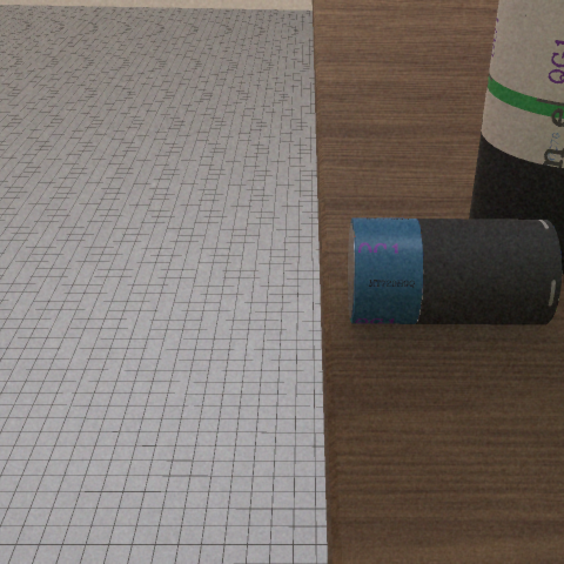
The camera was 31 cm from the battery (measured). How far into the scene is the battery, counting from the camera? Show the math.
Depth ≈ 31.0 cm (given)
Answer: 31.0 cm
